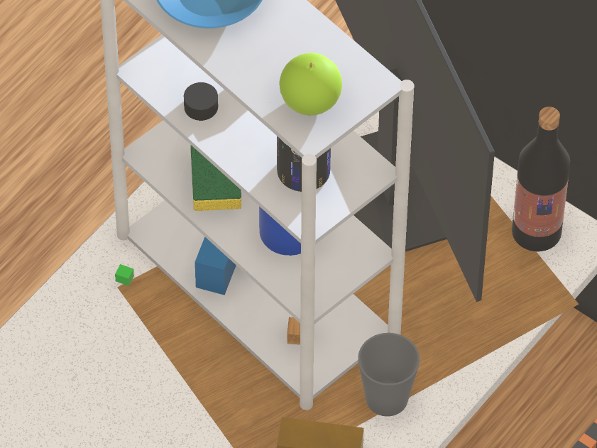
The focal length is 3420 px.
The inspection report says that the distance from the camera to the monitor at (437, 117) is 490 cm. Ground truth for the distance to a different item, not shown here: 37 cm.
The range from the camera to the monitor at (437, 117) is 490 cm.
